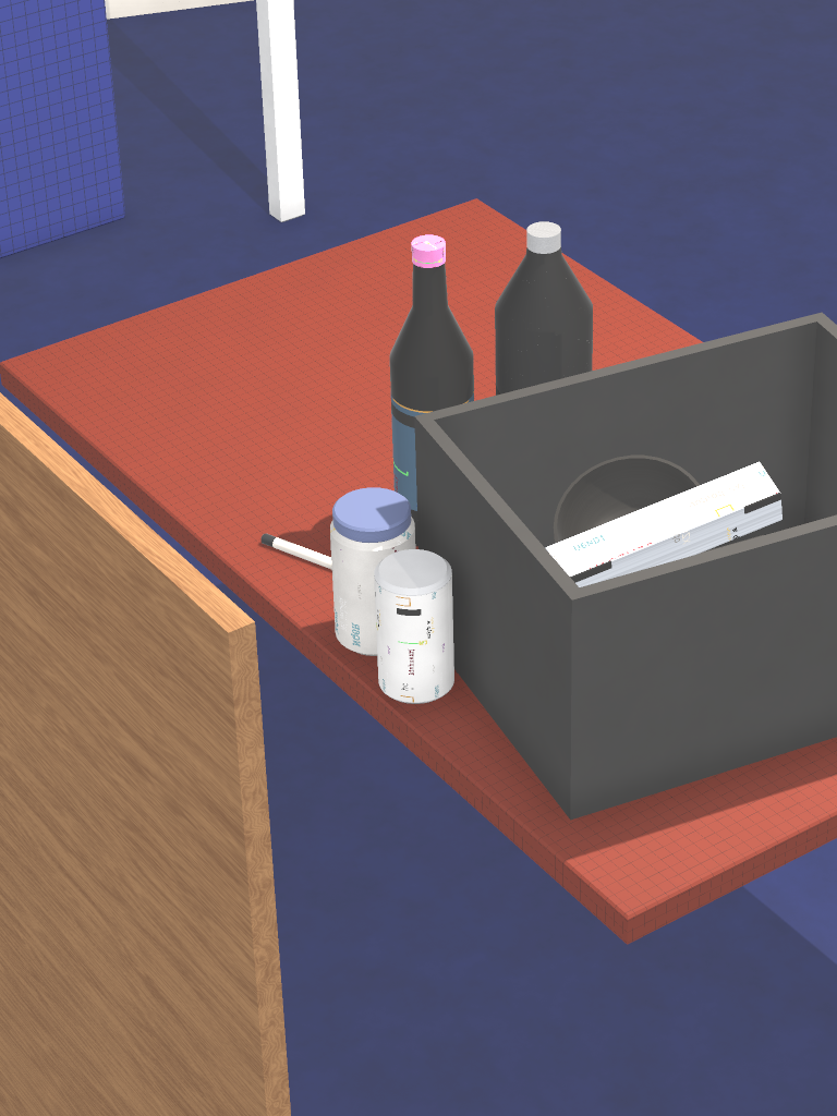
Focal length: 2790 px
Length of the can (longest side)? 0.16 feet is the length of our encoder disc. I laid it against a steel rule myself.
About 0.4 feet, I think.

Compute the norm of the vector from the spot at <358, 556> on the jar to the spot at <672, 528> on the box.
The distance is about 0.9 feet.

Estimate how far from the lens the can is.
The camera is 7.7 feet from the can.

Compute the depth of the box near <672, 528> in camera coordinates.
About 7.6 feet.

